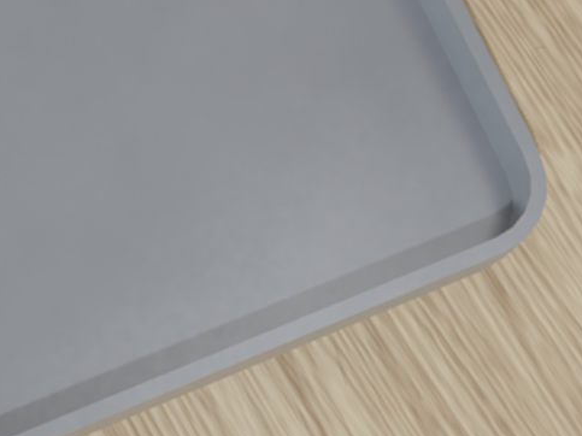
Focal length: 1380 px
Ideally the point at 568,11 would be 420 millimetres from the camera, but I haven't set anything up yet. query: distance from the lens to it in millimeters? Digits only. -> 513
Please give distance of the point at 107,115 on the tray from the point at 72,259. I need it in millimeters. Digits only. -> 53
